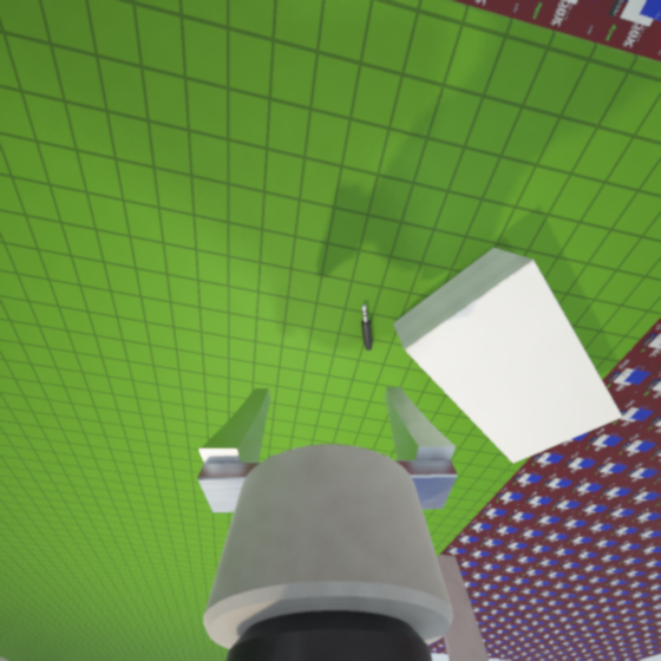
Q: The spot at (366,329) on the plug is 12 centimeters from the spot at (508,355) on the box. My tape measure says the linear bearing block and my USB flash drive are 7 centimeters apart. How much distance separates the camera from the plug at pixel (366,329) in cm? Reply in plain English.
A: 24 centimeters from the camera.
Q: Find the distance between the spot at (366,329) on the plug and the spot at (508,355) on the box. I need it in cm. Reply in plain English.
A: Straight line: 12 centimeters.
